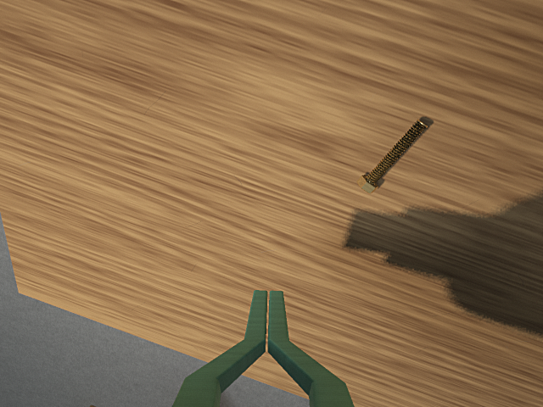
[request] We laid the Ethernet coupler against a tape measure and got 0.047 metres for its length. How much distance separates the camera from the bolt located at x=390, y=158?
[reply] I'd say 0.147 metres.
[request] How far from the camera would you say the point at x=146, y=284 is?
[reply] The depth is 0.236 metres.
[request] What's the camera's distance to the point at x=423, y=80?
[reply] It's 0.135 metres away.
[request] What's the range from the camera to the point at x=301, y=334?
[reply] I'd say 0.23 metres.
